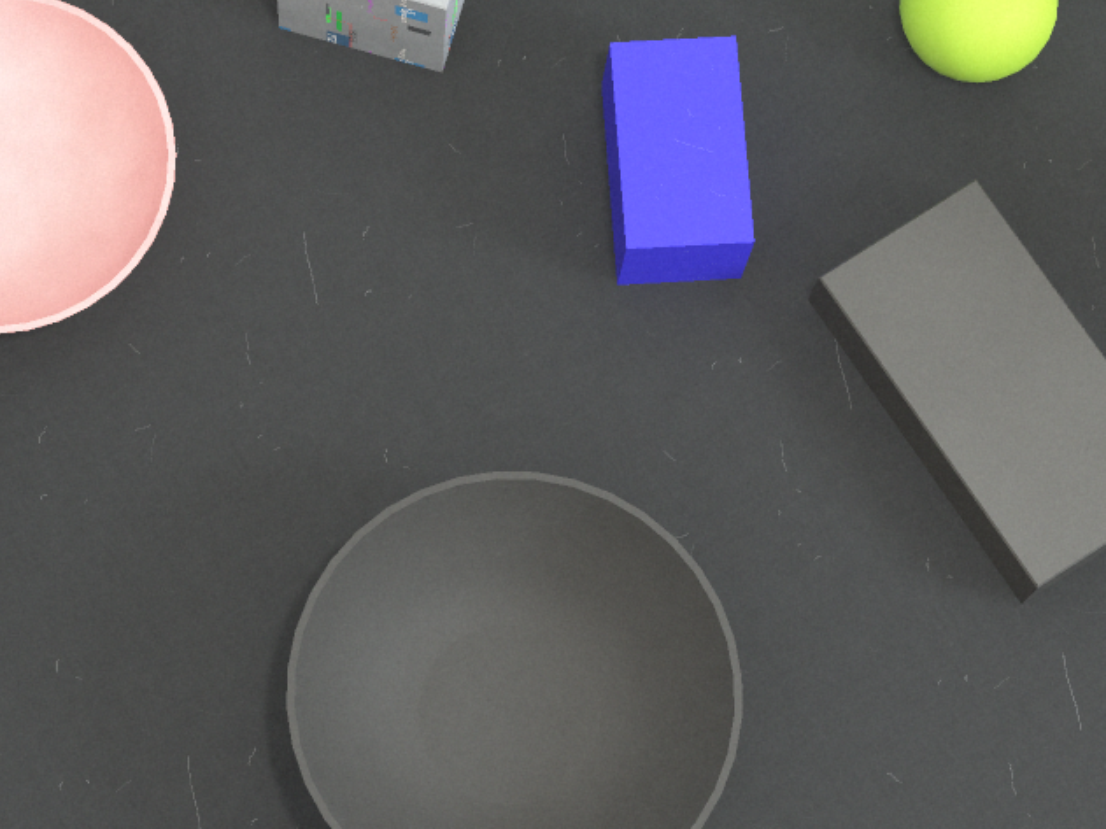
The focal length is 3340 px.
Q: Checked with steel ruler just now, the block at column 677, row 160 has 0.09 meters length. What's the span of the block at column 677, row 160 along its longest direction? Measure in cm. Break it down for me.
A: Actual size = 9.0 cm (your figure)
Answer: 9.0 cm
